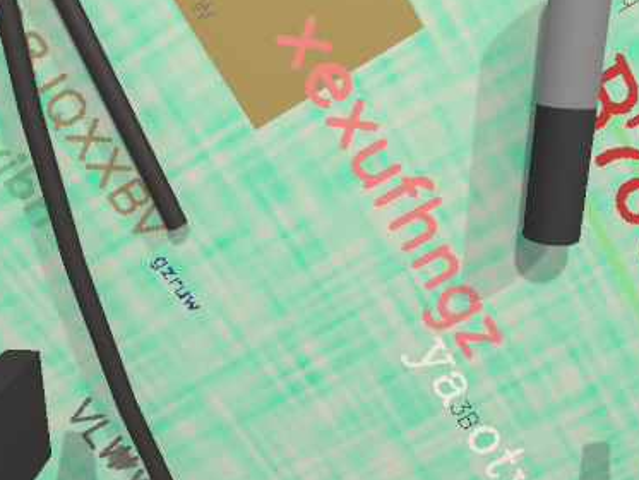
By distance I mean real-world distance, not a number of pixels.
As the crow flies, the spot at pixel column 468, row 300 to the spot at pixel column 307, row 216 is 3.6 centimeters.
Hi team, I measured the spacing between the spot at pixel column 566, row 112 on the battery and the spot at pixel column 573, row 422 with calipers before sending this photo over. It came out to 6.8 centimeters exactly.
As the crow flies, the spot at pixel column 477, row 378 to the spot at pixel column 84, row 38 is 9.8 centimeters.
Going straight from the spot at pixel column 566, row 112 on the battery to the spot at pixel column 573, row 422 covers 6.8 centimeters.
